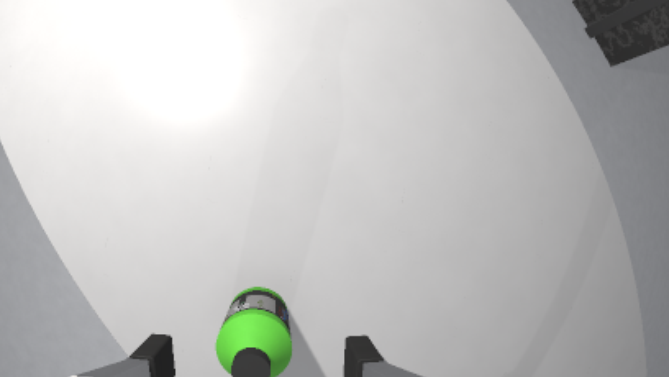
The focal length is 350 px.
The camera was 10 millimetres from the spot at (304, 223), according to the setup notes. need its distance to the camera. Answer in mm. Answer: It looks closer to 375 millimetres, so I'd double-check that 10 millimetres.
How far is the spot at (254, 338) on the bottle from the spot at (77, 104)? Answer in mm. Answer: around 345 millimetres
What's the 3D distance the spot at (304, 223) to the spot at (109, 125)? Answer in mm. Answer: around 256 millimetres
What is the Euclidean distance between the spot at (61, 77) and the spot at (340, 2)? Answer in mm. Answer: around 365 millimetres
